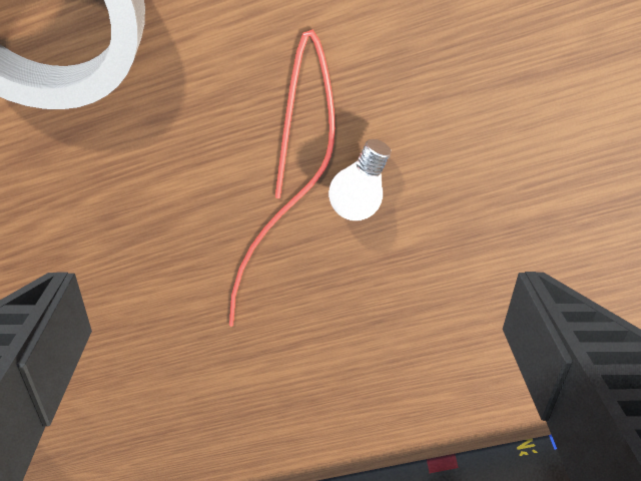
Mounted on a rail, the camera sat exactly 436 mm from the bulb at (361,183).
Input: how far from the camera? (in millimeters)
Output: 436 mm
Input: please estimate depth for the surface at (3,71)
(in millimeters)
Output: 361 mm
